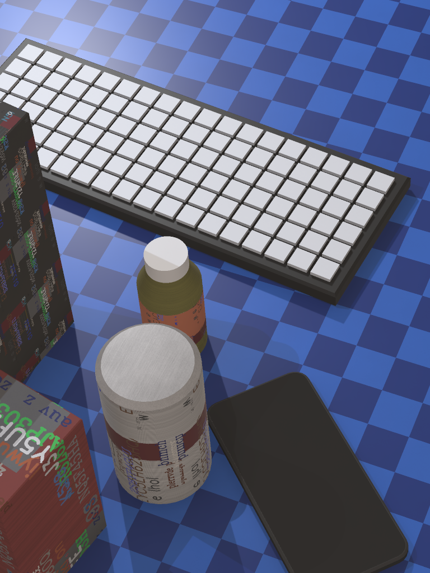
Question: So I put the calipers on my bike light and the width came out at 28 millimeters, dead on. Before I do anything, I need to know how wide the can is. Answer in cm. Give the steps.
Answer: Distance ≈ 92.0 cm
Edge pixels: (105, 421), (205, 405)
Span in pixels = √((205 − 105)² + (421 − 405)²) = 101 px
Focal length ≈ 1460 px
Real span = distance × span in pixels ÷ focal length = 92.0 × 101 ÷ 1460 = 6.4 cm
